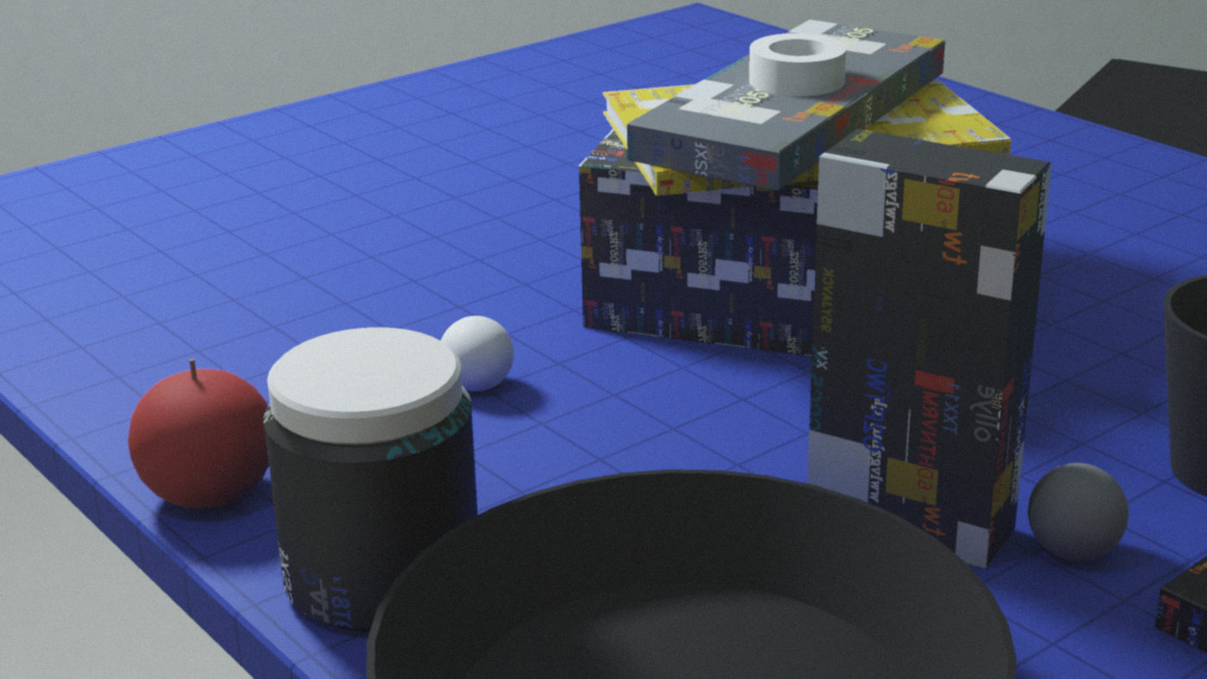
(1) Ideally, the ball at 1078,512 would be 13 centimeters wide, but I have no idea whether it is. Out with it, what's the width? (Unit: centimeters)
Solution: 4 centimeters
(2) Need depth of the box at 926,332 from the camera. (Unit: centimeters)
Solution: 74 centimeters
